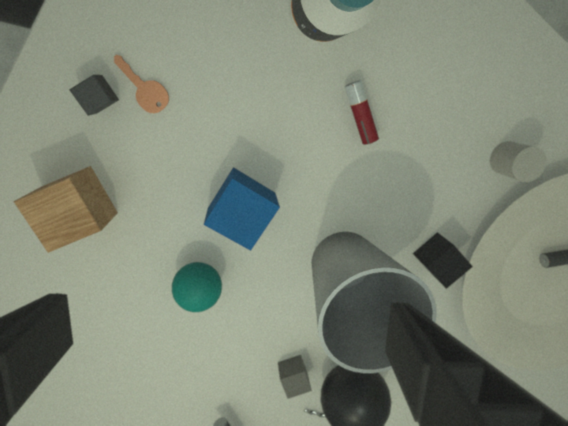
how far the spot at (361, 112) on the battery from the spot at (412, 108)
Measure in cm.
5 centimeters
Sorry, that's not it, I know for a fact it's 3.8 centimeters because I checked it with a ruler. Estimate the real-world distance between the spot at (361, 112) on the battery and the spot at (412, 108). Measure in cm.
3.8 centimeters
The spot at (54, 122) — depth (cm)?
23.5 centimeters
